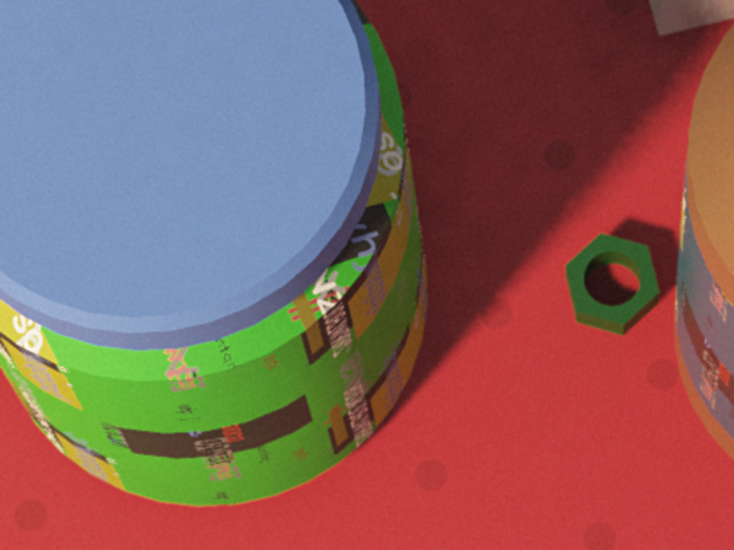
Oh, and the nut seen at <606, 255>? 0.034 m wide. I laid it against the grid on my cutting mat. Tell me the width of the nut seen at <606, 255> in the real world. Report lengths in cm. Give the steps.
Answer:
True size = 3.4 cm (given)
Answer: 3.4 cm
